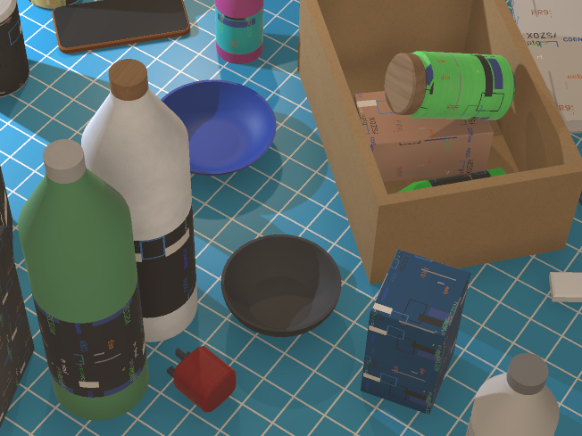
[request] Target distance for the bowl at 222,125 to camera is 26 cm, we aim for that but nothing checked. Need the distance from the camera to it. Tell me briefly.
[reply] The bowl at 222,125 sits 143.1 cm from the camera.
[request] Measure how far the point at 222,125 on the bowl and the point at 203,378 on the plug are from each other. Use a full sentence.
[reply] As the crow flies, the point at 222,125 on the bowl to the point at 203,378 on the plug is 33.9 cm.
